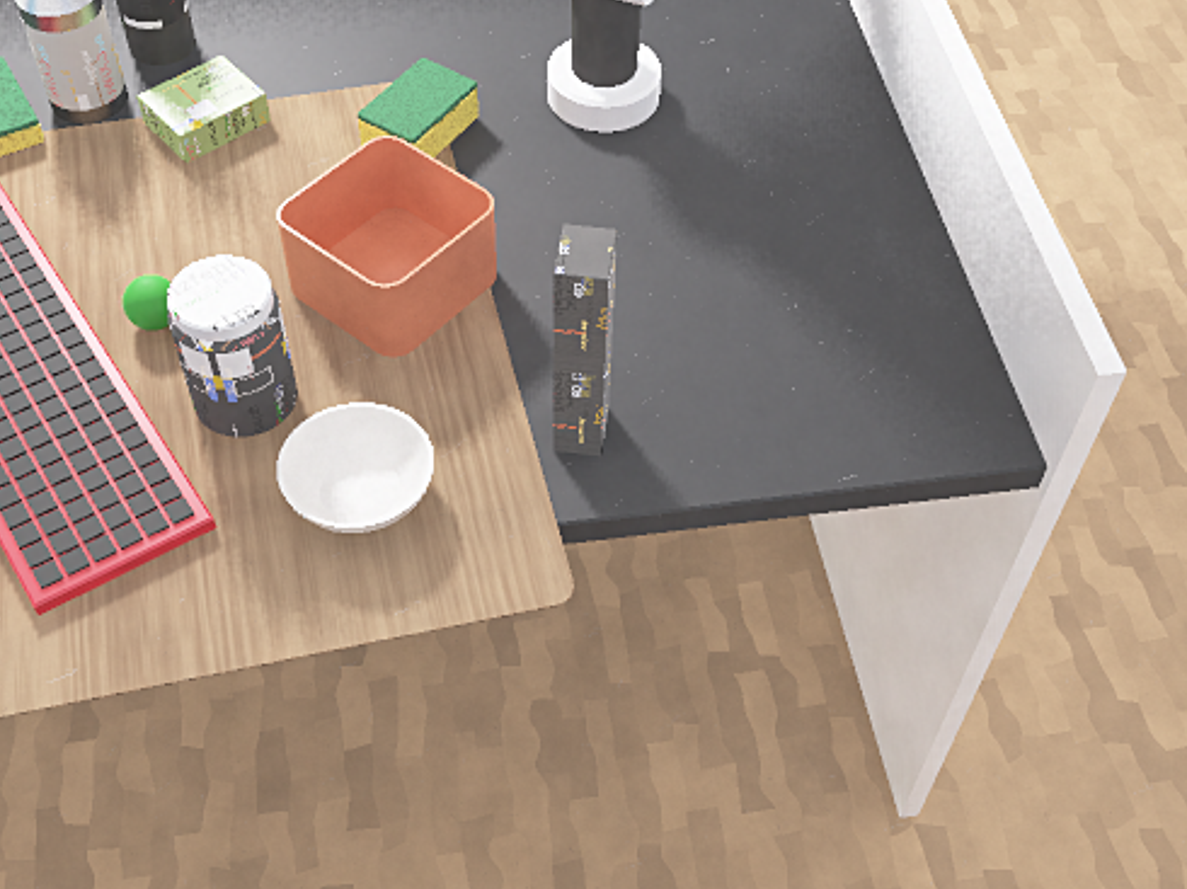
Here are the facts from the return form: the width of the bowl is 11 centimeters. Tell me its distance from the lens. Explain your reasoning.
Actual size = 11.0 cm (from the question)
Endpoints: (277, 467), (432, 467)
Apparent size = 432 - 277 = 155 px
Focal length ≈ 1500 px
Distance = focal length * actual size / apparent size = 1500 * 11.0 / 155 = 106.5 cm
